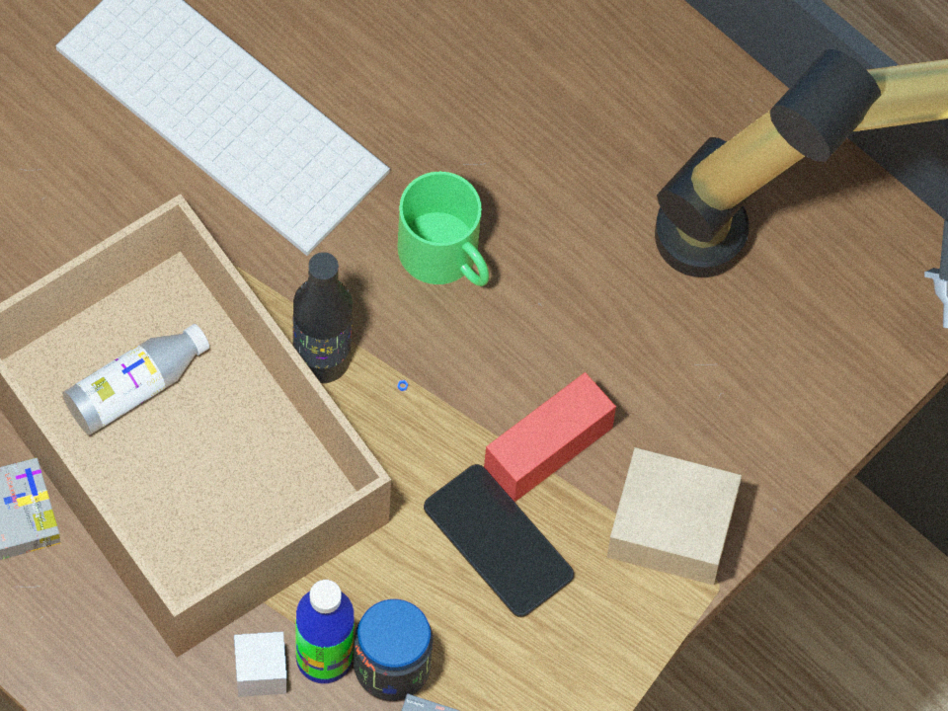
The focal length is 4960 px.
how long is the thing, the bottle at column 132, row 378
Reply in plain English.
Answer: Roughly 0.16 meters at its longest.
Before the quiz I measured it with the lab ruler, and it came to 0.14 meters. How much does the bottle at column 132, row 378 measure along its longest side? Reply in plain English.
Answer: The stated value is 0.14 meters.
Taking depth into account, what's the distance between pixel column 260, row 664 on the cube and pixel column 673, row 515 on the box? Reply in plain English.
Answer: It comes to 0.39 meters.
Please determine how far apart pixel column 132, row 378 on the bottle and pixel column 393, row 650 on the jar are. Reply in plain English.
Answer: 0.36 meters
